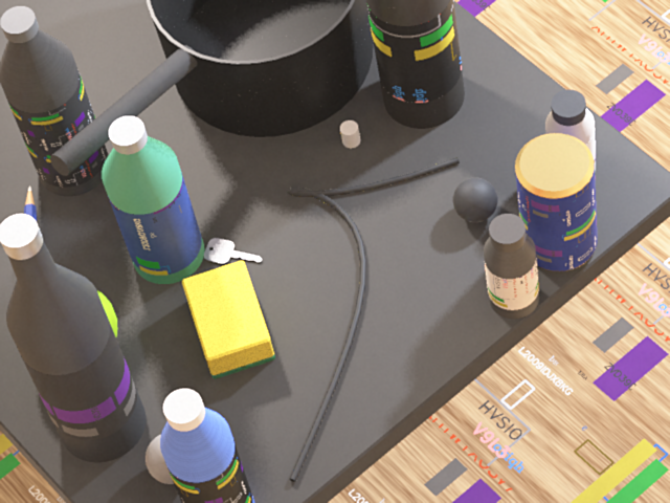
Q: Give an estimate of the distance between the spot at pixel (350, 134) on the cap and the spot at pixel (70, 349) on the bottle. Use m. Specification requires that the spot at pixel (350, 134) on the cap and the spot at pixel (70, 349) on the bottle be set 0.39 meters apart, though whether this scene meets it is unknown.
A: 0.4 meters
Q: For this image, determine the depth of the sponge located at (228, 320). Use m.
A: 1.88 meters
